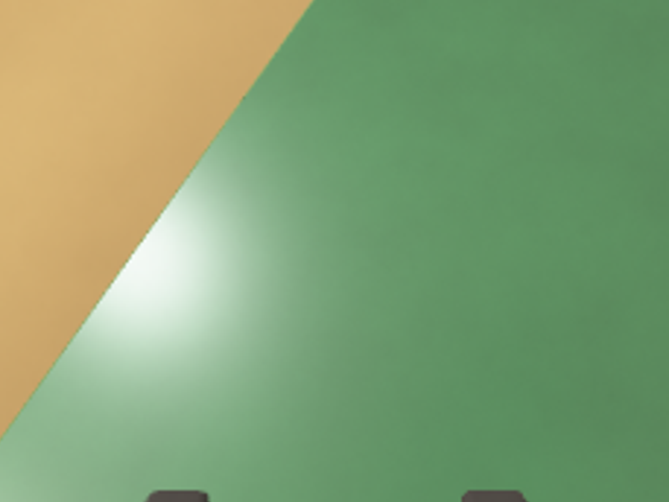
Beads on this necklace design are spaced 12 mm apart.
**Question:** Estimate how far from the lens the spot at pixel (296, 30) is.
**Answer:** 431 mm.

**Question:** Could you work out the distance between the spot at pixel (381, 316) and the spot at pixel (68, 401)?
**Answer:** It comes to 137 mm.

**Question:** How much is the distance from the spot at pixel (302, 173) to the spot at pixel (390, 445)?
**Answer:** I'd say 132 mm.

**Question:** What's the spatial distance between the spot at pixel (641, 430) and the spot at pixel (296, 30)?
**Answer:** Somewhere around 252 mm.

